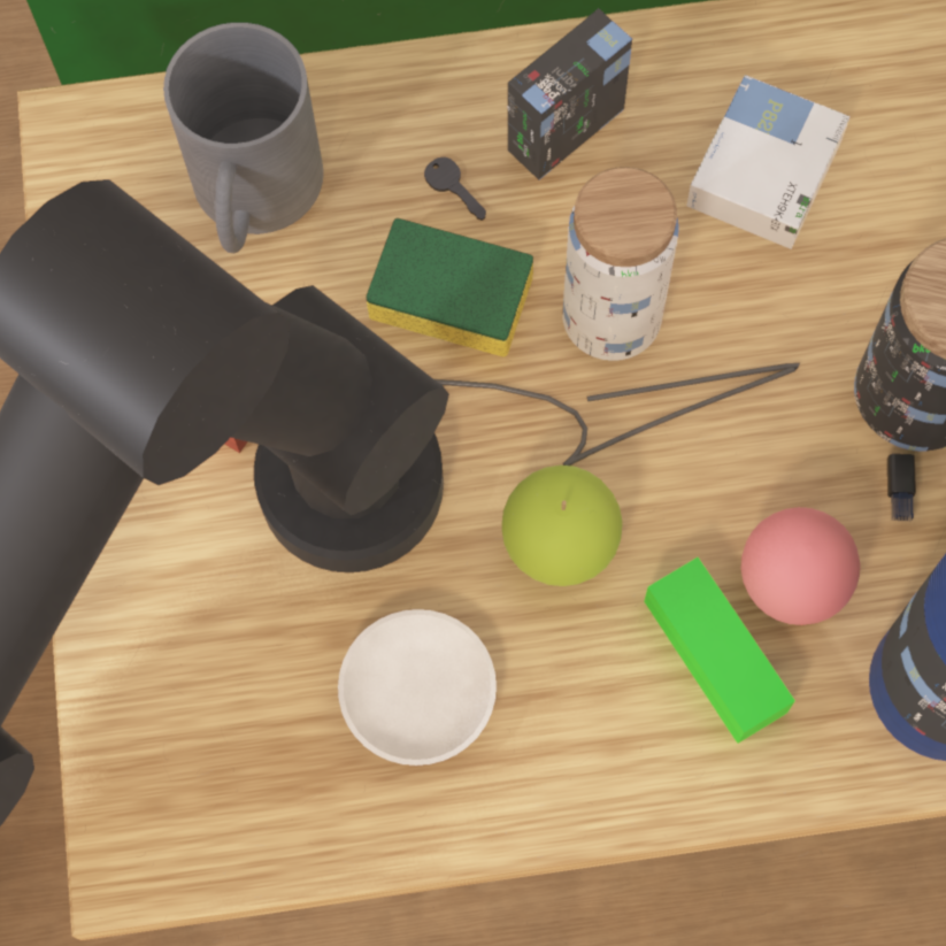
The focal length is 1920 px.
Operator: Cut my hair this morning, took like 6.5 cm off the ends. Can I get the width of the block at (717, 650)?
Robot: 3.9 cm
